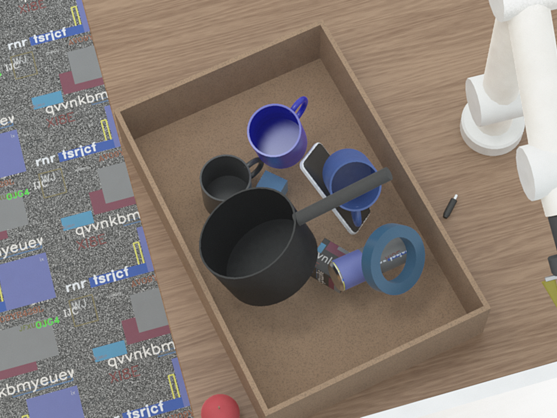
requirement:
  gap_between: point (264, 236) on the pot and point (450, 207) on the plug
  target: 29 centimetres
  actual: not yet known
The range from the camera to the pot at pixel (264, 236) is 237 centimetres.
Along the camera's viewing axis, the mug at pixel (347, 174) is 241 centimetres out.
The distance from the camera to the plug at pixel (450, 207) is 247 centimetres.
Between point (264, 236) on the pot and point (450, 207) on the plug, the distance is 34 centimetres.
